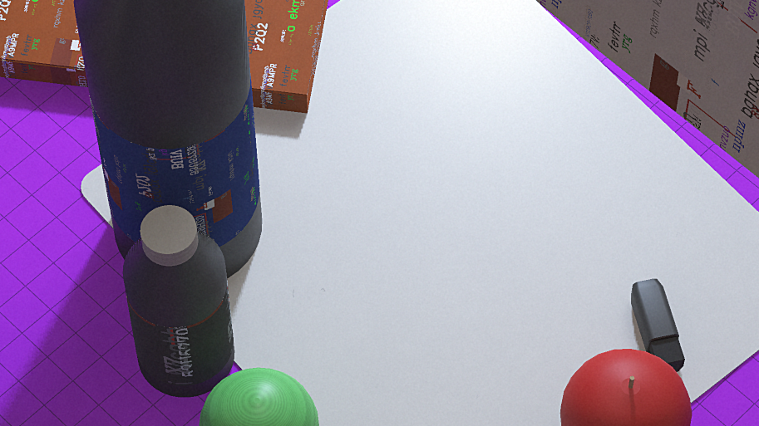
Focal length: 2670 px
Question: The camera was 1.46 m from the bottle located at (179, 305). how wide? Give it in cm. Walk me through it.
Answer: Distance ≈ 146.0 cm (as stated)
Edge pixels: (129, 309), (228, 293)
Apparent span = sqrt((228 - 129)^2 + (309 - 293)^2) = 100 px
True span = distance * apparent span / focal length = 146.0 * 100 / 2670 = 5.5 cm
